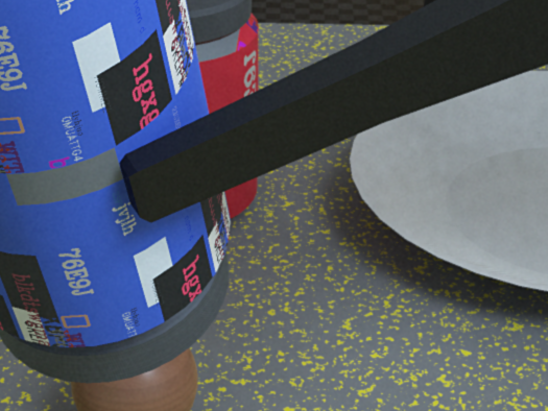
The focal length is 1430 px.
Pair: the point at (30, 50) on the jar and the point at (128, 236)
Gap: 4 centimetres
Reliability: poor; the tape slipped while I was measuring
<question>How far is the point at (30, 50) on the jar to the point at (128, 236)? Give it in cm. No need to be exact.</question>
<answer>About 6 centimetres</answer>
